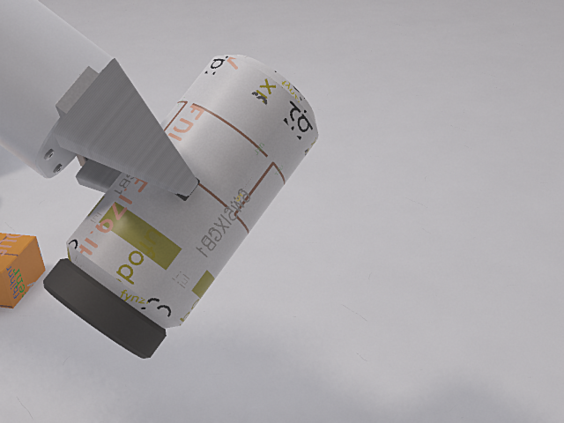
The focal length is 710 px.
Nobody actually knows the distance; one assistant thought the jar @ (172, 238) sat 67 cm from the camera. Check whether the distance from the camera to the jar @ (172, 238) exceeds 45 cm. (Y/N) N
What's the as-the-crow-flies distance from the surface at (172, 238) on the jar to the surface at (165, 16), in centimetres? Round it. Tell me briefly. That's roughly 100 cm.
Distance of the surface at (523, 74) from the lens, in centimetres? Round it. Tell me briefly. It's 91 cm away.
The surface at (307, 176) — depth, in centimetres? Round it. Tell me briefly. That's 71 cm.
